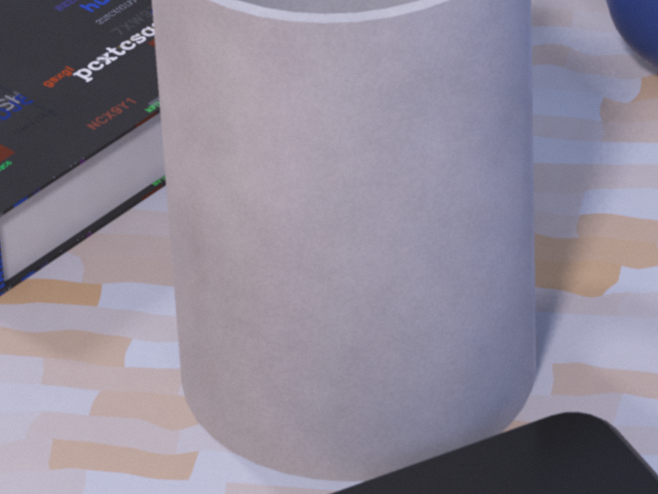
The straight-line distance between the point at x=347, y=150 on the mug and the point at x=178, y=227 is 5.5 centimetres.
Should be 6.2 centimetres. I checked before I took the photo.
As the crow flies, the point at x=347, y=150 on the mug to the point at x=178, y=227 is 6.2 centimetres.
